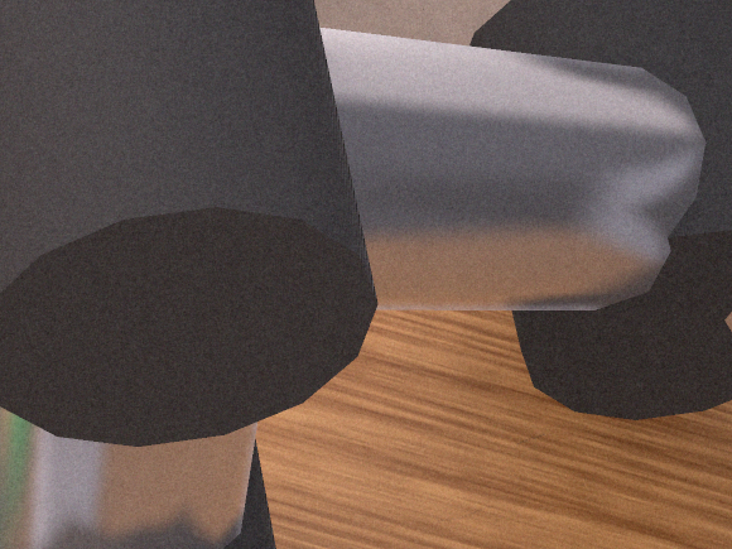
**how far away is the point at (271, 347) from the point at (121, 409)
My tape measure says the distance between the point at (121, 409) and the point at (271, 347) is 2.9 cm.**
2.9 cm

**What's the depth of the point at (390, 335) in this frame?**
100 cm

